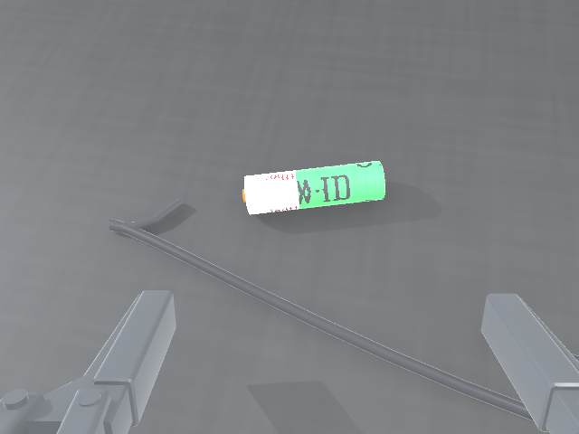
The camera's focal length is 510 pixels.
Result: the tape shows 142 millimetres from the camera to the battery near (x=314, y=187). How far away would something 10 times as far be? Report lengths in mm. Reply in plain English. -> It works out to 1420 millimetres.
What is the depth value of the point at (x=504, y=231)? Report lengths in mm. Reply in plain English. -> Depth: 142 millimetres.
